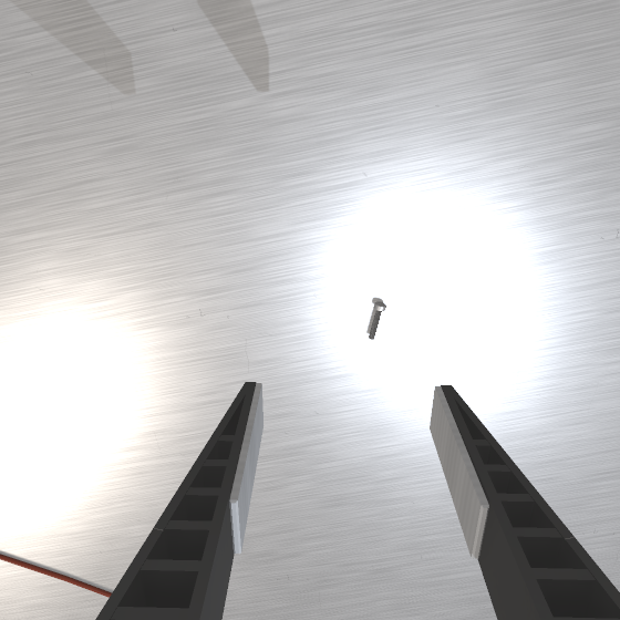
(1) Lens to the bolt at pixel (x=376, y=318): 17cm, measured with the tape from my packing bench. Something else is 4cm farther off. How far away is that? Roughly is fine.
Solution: 21cm
